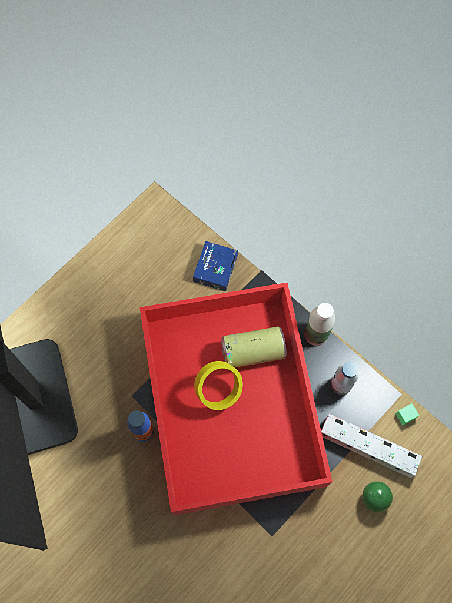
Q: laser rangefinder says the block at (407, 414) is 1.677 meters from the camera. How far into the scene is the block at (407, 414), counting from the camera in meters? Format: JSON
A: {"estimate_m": 1.677}
